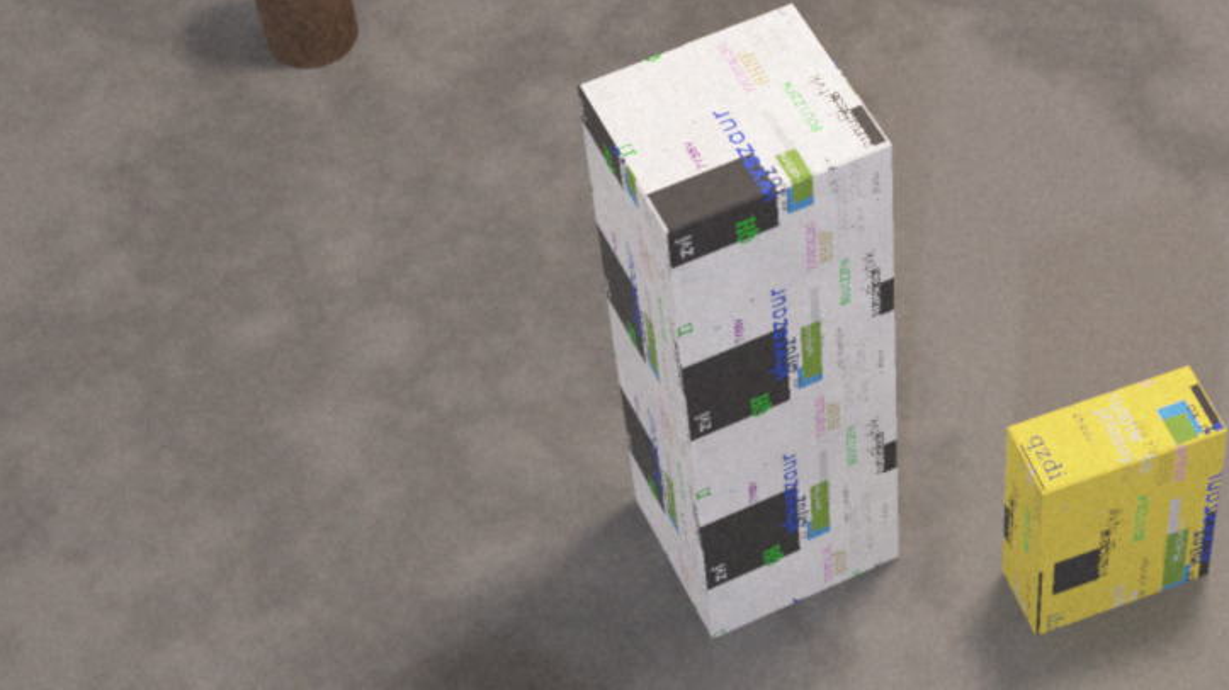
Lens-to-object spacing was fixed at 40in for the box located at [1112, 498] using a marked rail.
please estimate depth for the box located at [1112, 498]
40in
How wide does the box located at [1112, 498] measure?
3.5in
